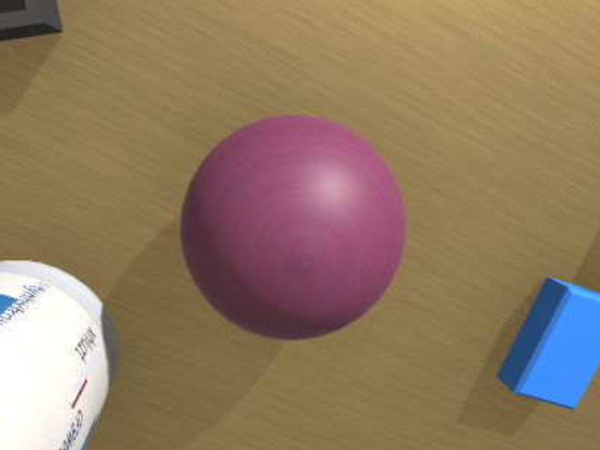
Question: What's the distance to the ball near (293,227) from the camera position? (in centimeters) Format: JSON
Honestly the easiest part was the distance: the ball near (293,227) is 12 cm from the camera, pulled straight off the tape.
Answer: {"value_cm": 12}

